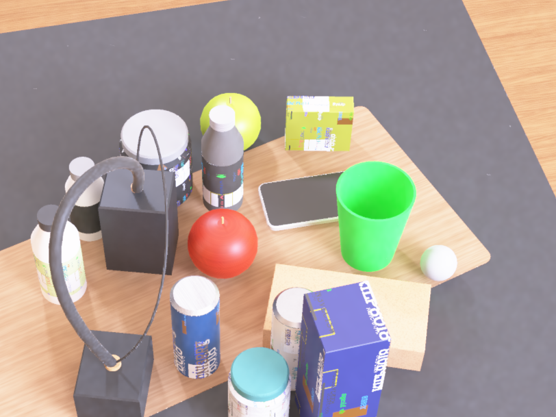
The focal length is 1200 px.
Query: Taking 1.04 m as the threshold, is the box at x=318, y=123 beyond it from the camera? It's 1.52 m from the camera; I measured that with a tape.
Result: Yes.
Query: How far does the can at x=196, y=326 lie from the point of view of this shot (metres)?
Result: Approximately 1.27 m.
